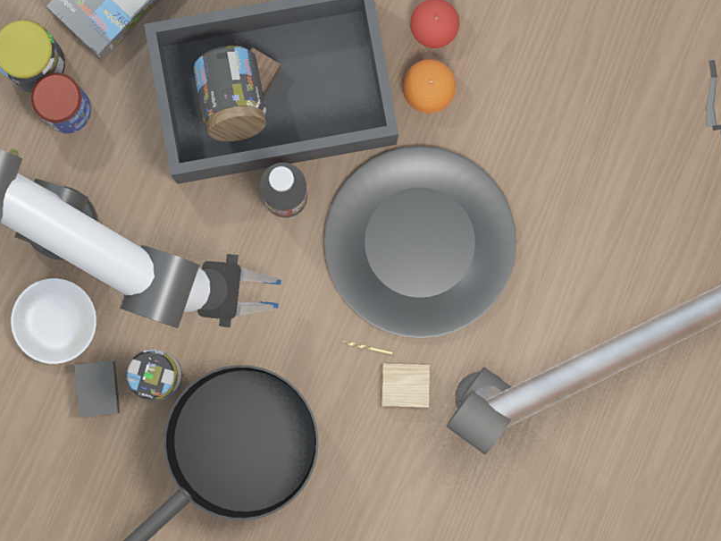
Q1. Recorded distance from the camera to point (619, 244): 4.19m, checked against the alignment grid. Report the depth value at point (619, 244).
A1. The depth is 4.19m.

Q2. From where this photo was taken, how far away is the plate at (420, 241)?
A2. 4.18m from the camera.

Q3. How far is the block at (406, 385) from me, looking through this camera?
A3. That's 4.13m.

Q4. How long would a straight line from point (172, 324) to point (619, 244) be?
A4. It comes to 0.96m.

